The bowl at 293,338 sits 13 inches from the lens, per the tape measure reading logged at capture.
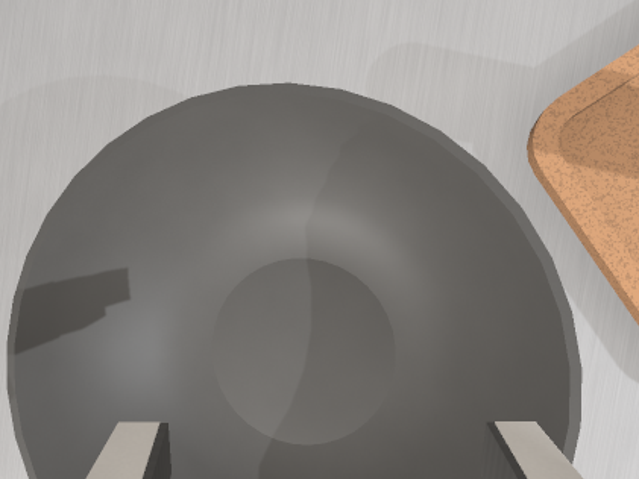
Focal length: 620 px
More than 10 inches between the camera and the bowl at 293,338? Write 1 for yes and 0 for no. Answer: 1
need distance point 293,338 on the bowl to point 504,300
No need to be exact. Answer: About 4 inches
